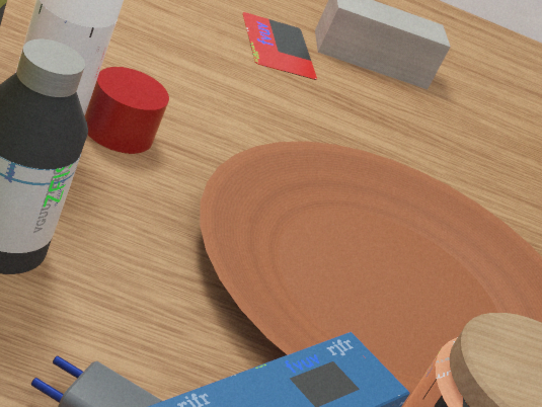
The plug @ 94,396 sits 493 mm from the camera.
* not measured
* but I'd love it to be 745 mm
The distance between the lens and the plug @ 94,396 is 493 mm.
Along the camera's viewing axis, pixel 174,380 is 550 mm out.
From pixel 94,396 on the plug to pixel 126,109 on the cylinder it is 233 mm.
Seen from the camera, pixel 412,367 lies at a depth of 625 mm.
